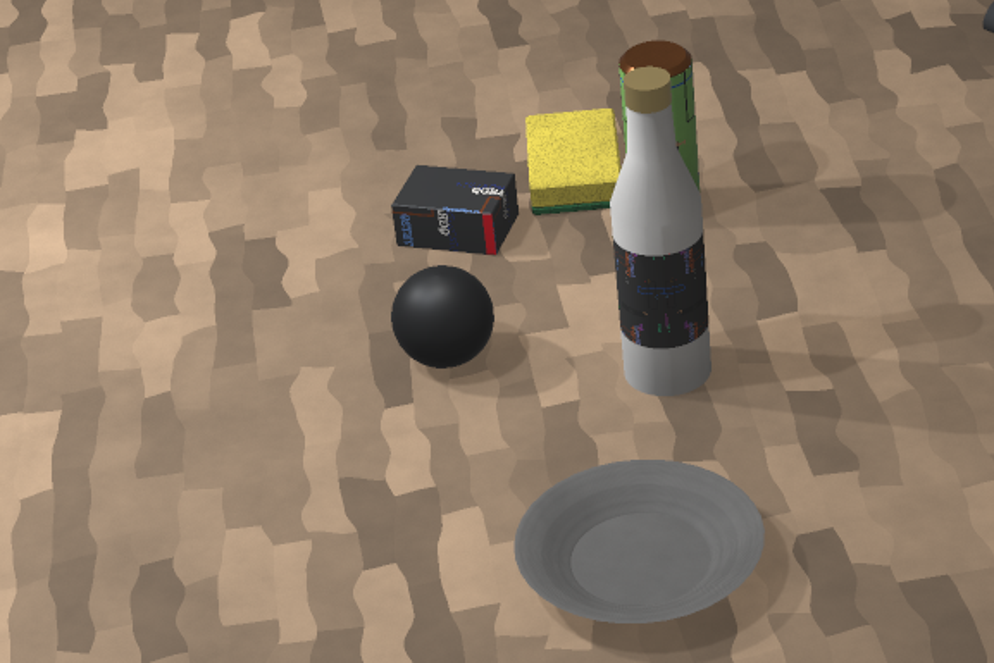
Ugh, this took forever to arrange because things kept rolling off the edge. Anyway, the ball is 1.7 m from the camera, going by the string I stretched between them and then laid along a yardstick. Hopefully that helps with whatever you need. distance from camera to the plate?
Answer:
1.57 m
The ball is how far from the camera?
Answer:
1.7 m
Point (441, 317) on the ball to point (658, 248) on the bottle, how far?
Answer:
0.17 m
